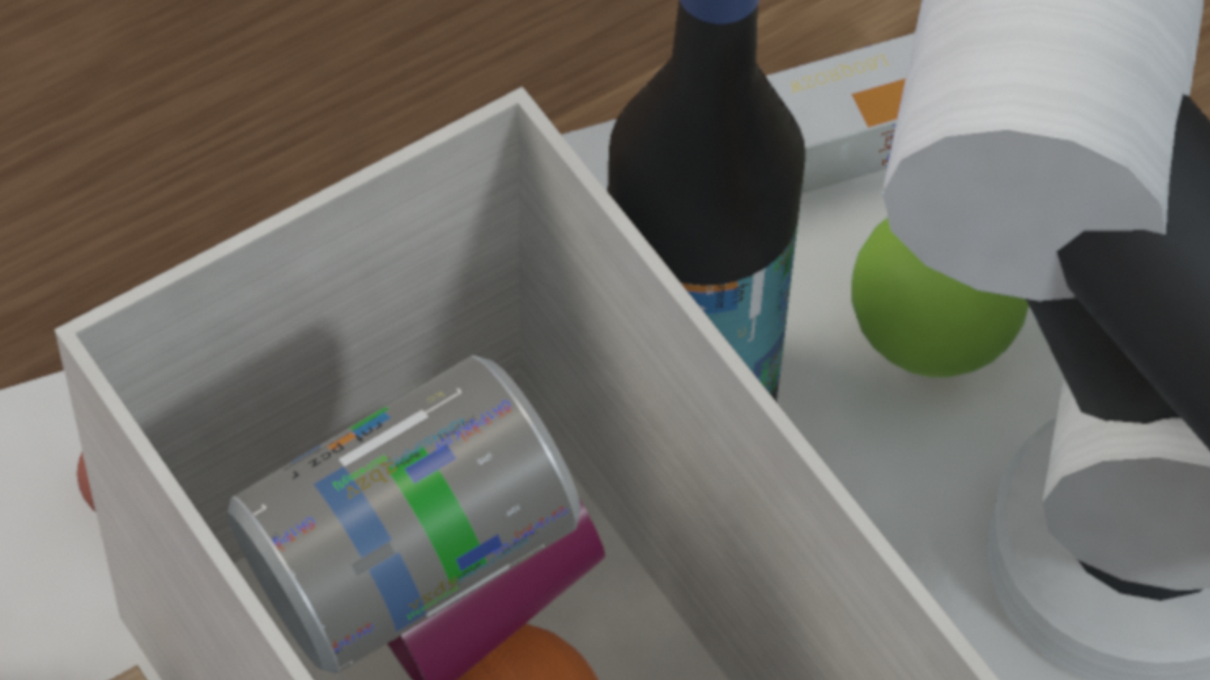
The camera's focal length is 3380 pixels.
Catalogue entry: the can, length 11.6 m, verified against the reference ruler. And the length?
I think there's been a mix-up: it looks like 11.6 centimeters, not 11.6 m.

